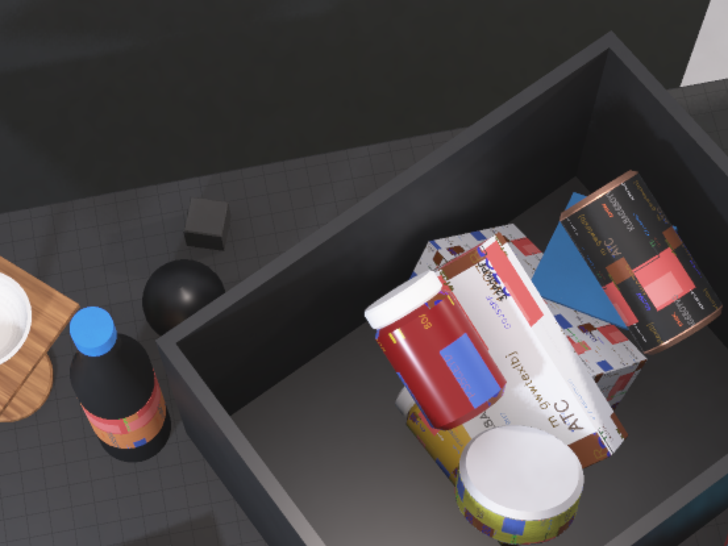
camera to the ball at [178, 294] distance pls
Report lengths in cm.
~135.5 centimetres.
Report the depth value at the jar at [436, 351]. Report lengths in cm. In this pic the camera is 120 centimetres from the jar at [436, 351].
120 centimetres.
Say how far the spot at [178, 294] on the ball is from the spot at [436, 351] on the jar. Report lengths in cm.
~27.1 centimetres.
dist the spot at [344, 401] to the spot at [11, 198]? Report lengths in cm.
~68.4 centimetres.
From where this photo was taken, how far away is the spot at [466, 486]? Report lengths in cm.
~119.6 centimetres.
